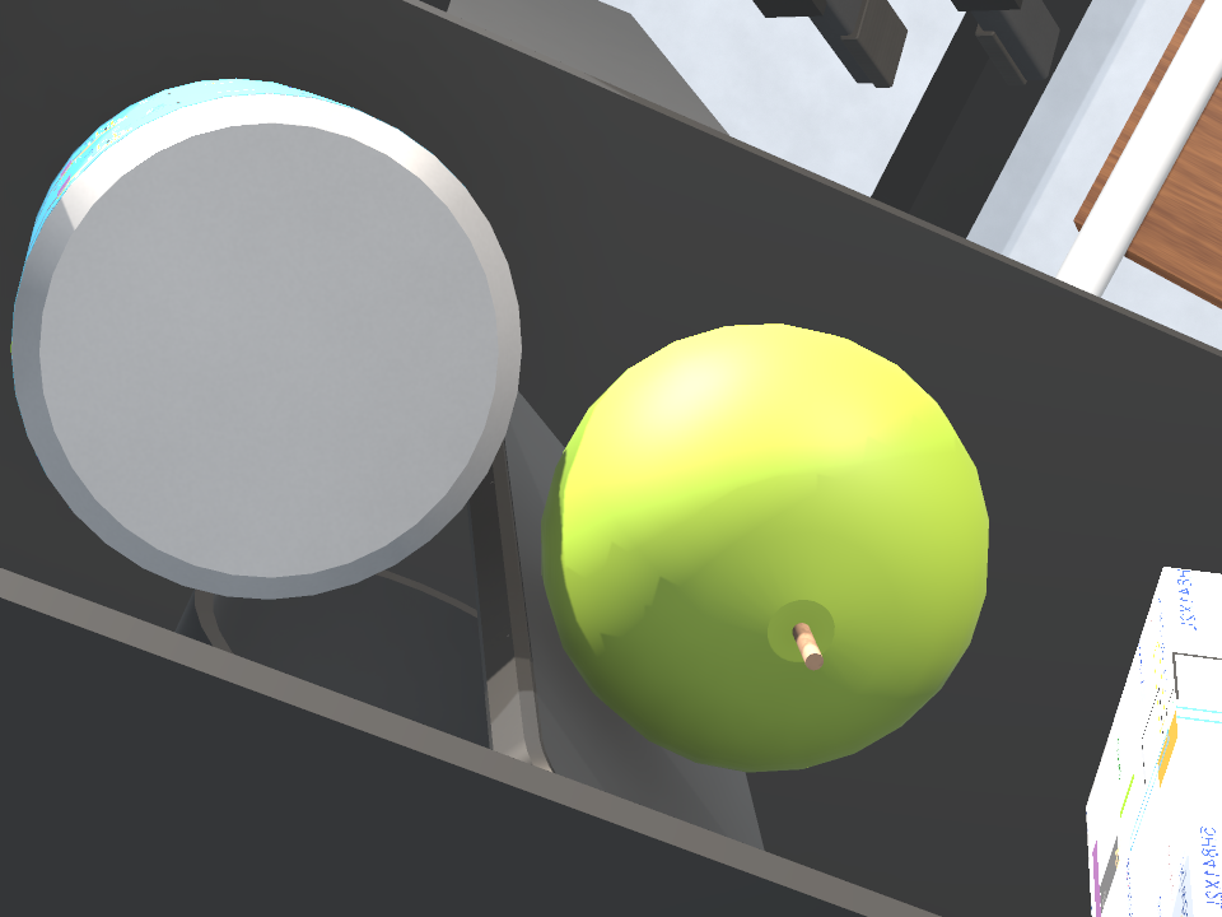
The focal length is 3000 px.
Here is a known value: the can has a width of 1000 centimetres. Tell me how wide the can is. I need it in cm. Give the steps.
1000 centimetres can't be right, so I'll go by the picture.
Depth ≈ 43.6 cm
Edges: (21, 278), (512, 409)
Span in the image = √((512 - 21)² + (409 - 278)²) = 508 px
True span = depth · span in the image / focal length = 43.6 · 508 / 3000 = 7.4 cm
